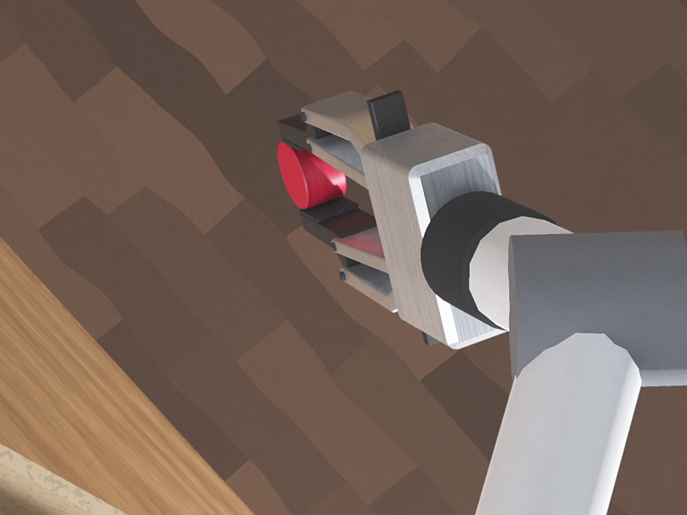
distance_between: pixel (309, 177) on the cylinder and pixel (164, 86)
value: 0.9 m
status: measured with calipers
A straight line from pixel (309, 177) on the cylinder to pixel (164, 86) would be 0.9 m long.
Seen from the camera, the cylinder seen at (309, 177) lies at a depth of 1 m.
